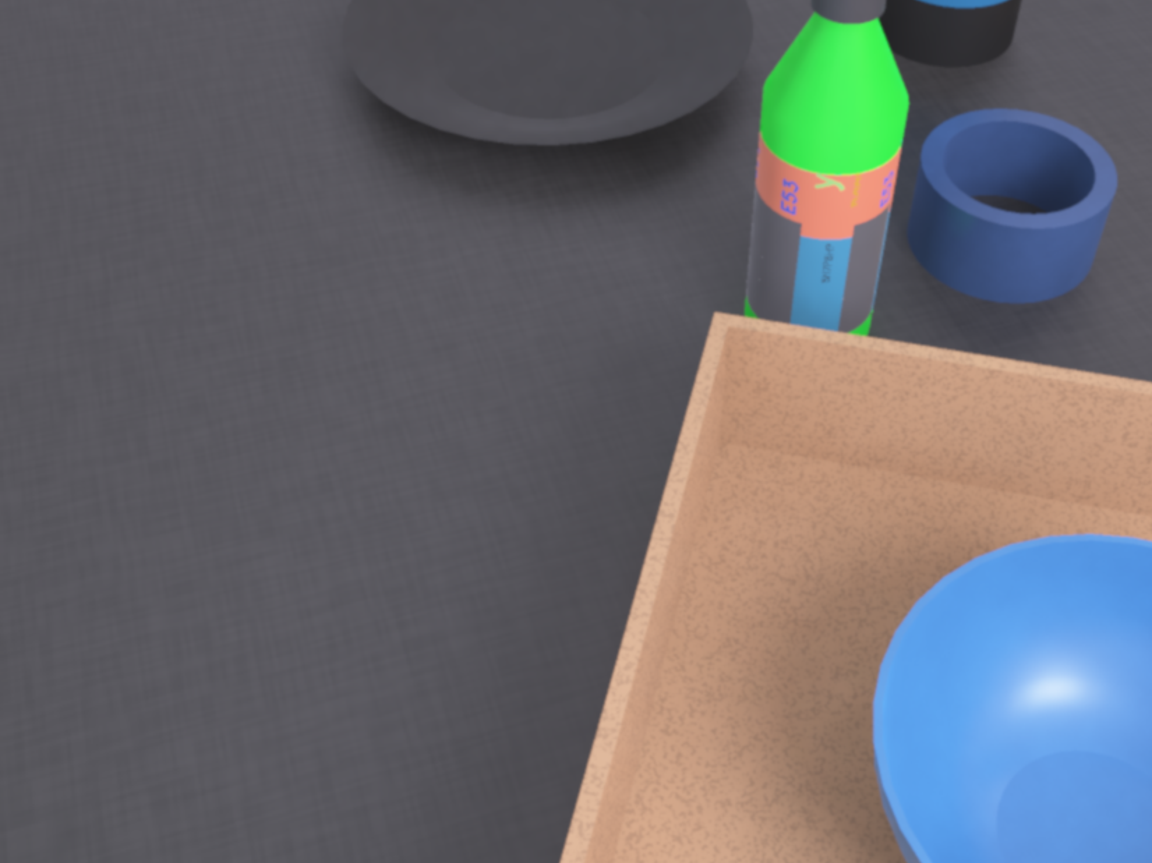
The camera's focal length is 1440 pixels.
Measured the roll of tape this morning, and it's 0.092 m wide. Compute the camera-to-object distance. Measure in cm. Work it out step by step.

Physical span = 9.2 cm (as stated)
Opposite edges: (916, 187), (1103, 224)
Apparent span = sqrt((1103 - 916)**2 + (224 - 187)**2) = 191 px
Distance = focal length * physical span / apparent span = 1440 * 9.2 / 191 = 69.4 cm
